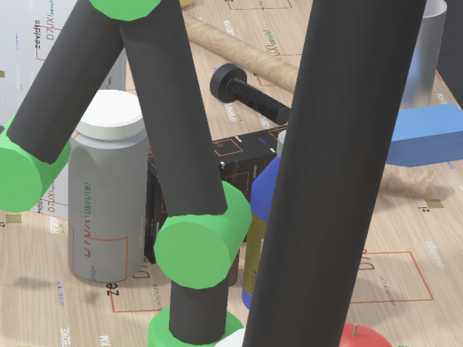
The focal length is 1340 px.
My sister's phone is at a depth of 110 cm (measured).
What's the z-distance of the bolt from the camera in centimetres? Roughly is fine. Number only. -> 134
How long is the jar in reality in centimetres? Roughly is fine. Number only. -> 16
